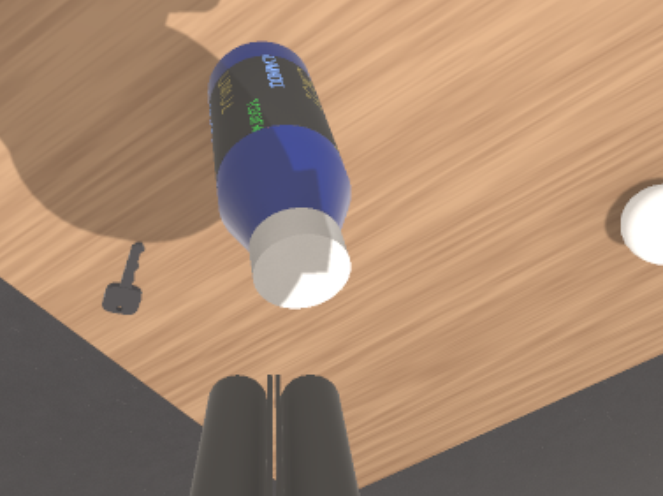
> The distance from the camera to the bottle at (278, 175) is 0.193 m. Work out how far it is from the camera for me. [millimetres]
193
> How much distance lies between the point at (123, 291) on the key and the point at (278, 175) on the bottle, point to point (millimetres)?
163
